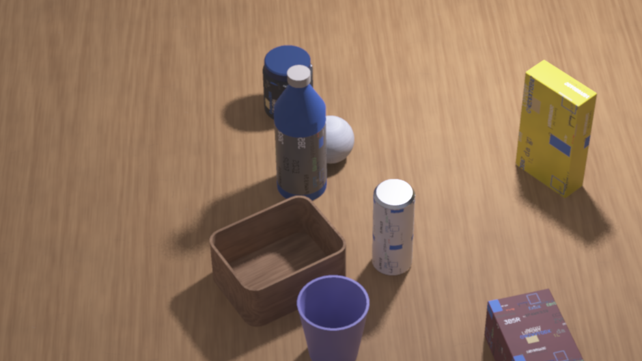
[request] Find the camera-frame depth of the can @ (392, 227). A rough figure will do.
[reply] About 2 metres from the camera.
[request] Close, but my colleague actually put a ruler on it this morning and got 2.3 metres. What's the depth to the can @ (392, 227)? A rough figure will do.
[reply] That's given as 2.3 metres.
